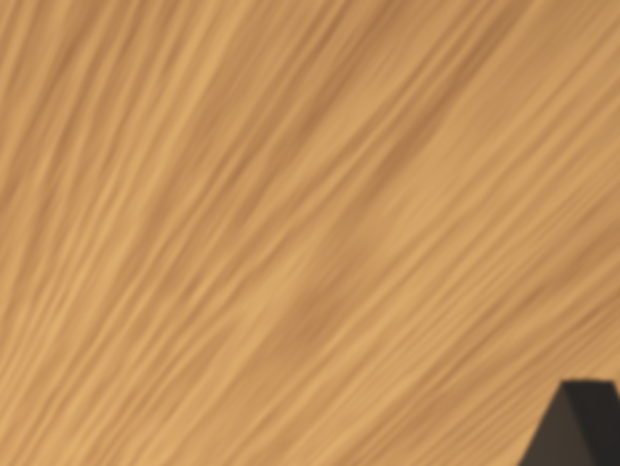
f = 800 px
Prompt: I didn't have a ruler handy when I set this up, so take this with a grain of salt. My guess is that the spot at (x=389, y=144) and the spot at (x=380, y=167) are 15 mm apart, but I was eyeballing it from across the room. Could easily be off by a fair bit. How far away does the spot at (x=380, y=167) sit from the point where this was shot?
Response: Estimated at 357 mm.

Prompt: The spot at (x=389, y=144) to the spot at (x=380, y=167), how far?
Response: About 12 mm, straight-line.

